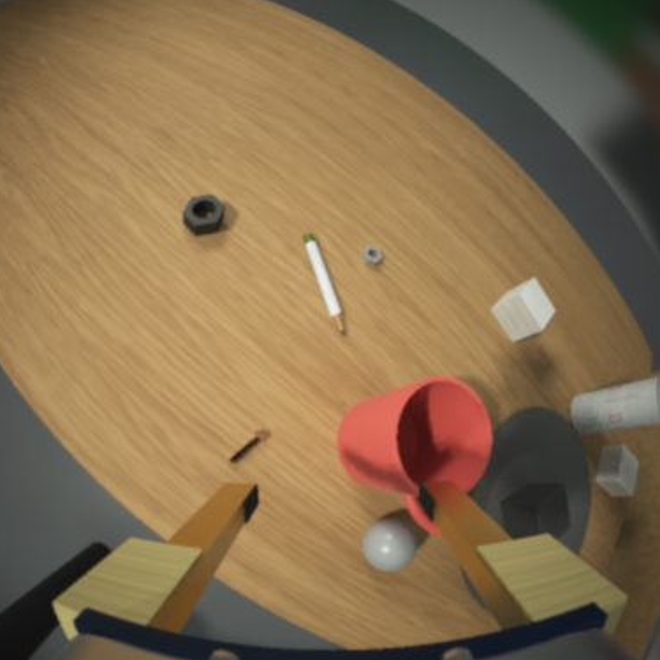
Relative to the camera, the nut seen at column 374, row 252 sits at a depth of 0.32 m.
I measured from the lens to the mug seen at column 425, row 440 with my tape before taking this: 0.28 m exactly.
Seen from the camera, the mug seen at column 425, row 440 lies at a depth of 0.28 m.
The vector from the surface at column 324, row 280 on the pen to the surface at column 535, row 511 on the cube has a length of 0.29 m.
